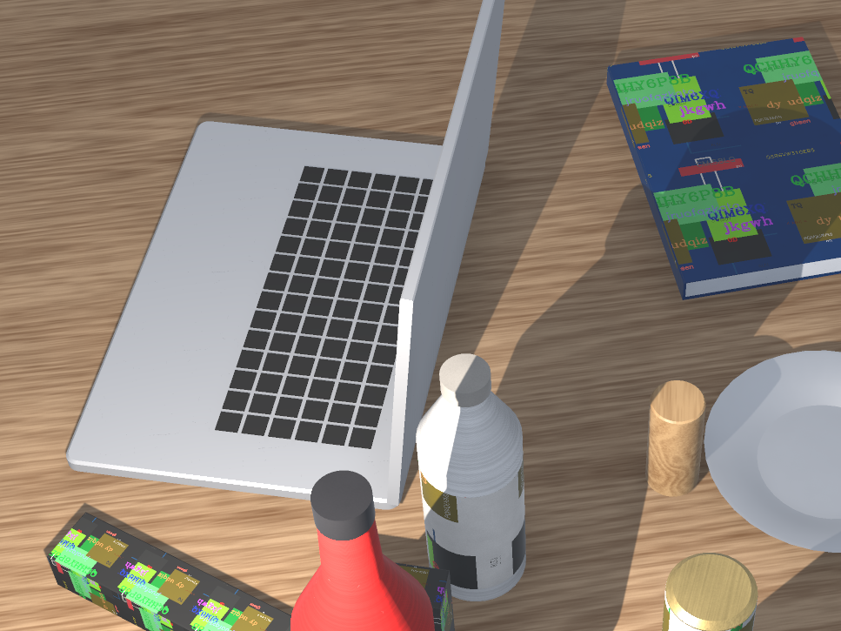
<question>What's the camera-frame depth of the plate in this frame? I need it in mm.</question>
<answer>1265 mm</answer>
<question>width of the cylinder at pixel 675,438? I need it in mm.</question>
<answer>36 mm</answer>
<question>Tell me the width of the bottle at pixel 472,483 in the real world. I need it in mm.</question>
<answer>63 mm</answer>
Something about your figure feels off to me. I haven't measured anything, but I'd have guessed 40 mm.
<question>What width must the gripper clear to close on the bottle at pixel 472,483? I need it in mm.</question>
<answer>63 mm</answer>
